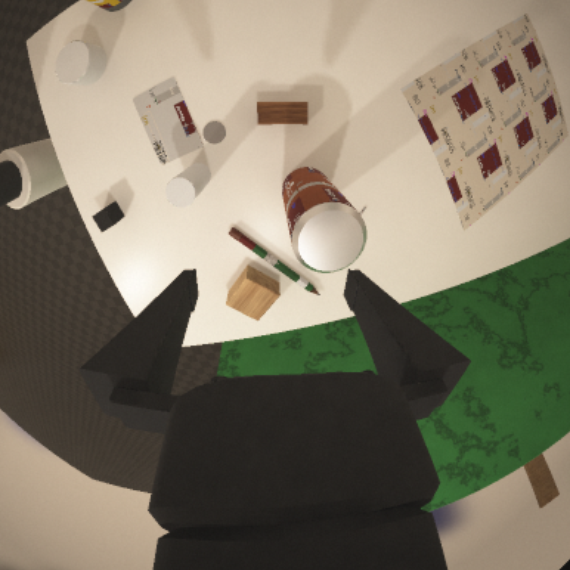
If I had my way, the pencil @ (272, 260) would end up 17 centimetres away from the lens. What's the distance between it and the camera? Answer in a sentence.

The depth is 33 centimetres.

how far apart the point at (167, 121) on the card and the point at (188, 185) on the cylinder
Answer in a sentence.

I'd say 10 centimetres.

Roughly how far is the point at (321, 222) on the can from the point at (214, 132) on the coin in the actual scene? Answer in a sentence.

I'd say 17 centimetres.

